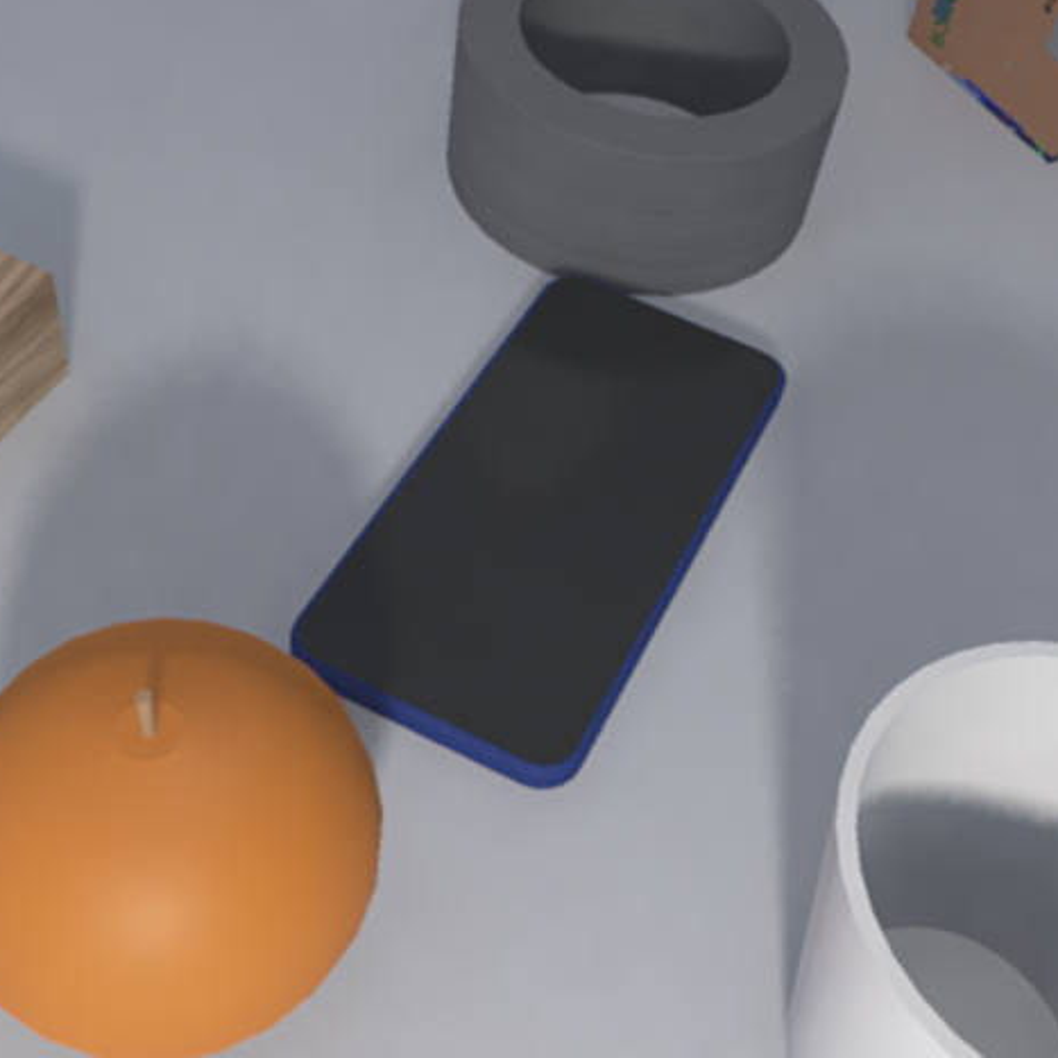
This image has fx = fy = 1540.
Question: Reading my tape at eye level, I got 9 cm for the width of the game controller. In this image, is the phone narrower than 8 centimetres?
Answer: Yes.

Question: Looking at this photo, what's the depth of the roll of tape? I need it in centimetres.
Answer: 39.4 centimetres.

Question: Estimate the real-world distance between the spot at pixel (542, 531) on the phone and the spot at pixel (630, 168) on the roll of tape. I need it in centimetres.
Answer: 10.1 centimetres.

